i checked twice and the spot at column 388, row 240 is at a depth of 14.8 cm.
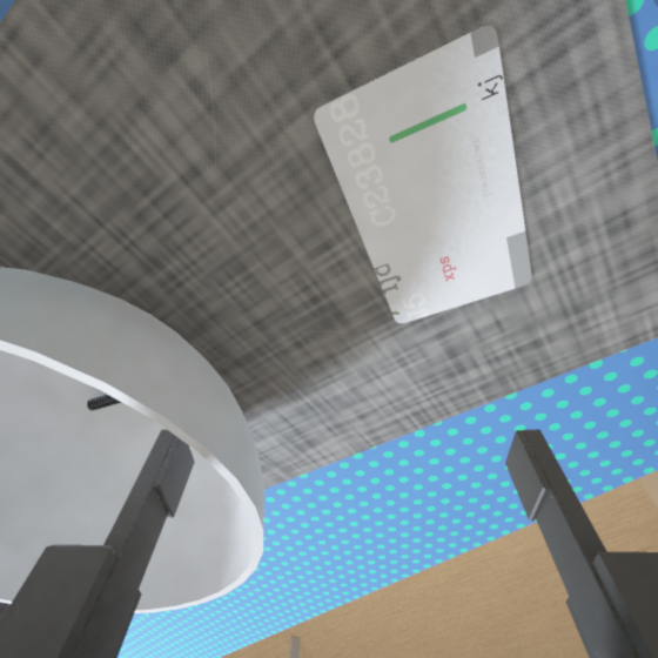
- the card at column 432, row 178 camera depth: 13.4 cm
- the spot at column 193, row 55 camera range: 11.6 cm
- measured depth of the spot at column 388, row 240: 14.8 cm
